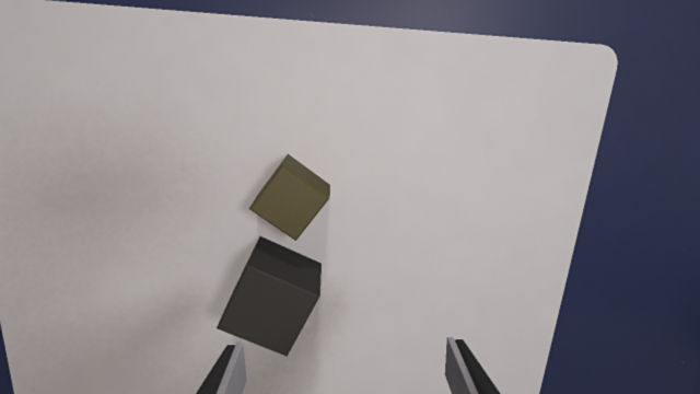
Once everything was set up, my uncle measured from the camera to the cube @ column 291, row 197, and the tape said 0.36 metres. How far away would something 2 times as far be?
0.72 metres
